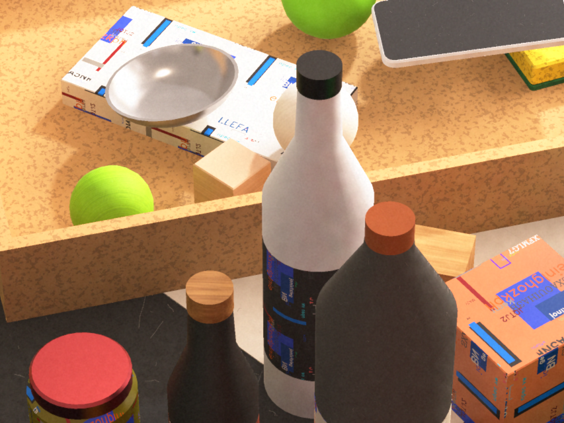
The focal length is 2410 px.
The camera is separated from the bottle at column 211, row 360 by 1.53 metres.
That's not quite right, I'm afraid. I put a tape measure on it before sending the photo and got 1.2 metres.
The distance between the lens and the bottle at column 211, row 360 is 1.2 metres.
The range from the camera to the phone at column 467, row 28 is 1.53 metres.
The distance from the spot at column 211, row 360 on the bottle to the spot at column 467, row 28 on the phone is 0.41 metres.
